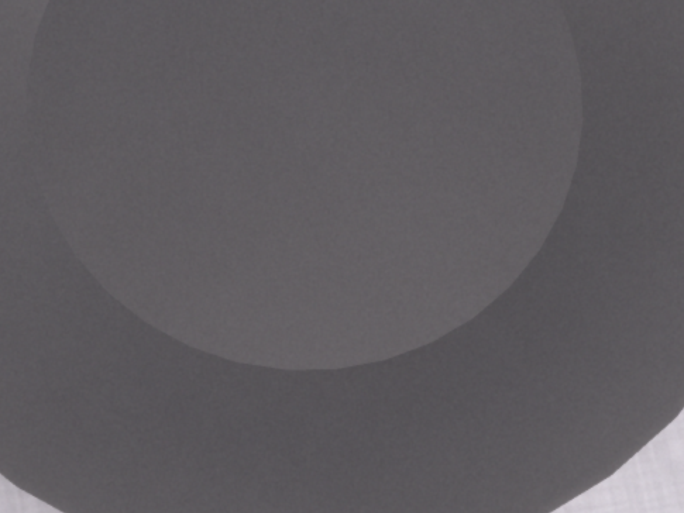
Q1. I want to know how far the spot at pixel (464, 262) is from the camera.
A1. around 21 inches

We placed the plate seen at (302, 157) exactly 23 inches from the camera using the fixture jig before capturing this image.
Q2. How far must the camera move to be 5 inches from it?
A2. 18 inches

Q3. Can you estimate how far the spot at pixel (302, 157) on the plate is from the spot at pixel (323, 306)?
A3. around 1.7 inches

